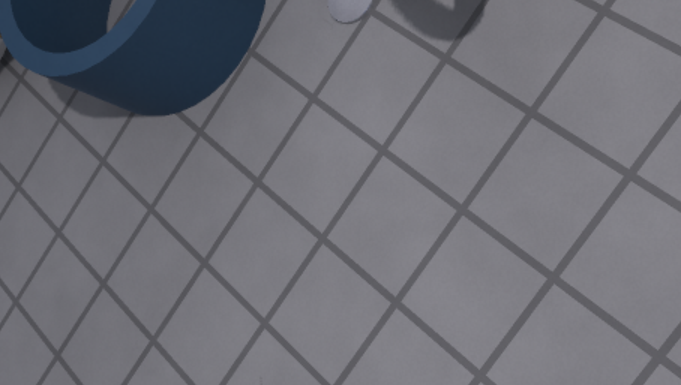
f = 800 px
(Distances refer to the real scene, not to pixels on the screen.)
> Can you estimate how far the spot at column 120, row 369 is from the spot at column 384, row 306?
about 116 mm
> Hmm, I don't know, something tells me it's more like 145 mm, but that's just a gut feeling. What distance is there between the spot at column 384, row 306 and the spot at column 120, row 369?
about 116 mm
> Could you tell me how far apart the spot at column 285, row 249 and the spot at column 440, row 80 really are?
about 79 mm
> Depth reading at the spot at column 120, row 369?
about 308 mm
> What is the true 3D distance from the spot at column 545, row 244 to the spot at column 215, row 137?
about 136 mm
